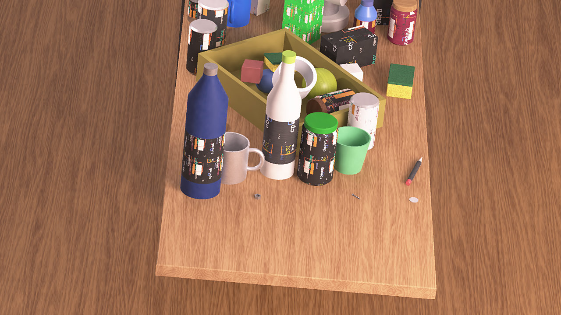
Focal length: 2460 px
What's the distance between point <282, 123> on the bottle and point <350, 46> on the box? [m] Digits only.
0.55
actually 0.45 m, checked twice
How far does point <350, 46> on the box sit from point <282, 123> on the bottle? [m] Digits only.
0.45
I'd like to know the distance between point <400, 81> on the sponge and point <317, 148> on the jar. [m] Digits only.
0.4
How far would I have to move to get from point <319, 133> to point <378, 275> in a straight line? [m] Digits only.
0.32
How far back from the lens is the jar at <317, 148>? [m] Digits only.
4.45
